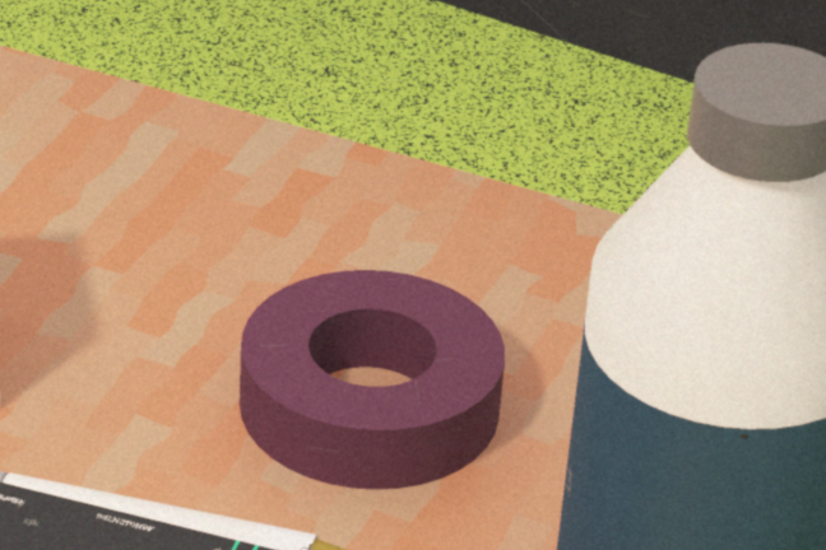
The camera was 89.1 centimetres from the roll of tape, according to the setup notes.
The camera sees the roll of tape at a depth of 89.1 centimetres.
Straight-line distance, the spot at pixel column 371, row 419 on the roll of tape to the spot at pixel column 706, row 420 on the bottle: 17.1 centimetres.
